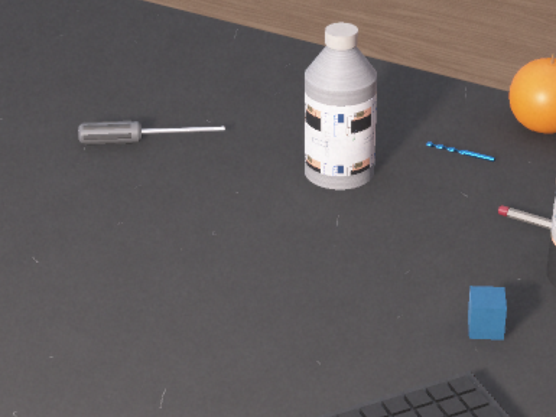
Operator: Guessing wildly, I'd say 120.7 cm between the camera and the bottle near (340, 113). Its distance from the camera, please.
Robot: 134.8 cm
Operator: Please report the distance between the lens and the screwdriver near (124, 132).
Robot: 145.7 cm
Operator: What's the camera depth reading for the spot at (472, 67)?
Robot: 312.2 cm
